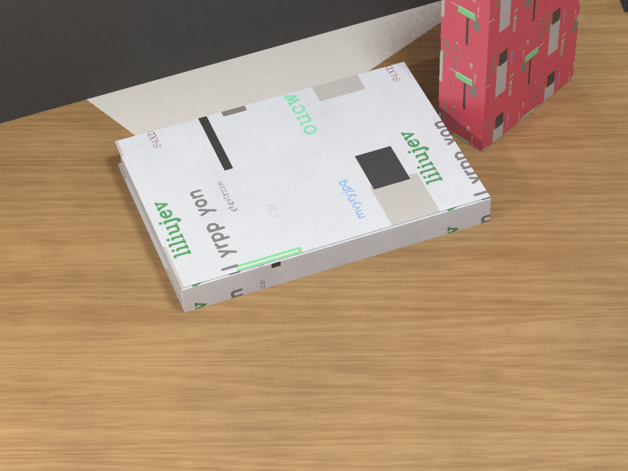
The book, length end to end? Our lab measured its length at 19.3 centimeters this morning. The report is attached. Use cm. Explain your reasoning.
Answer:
Physical size ≈ 19.3 cm (given)
There's nothing to calculate: the length is 19.3 cm.
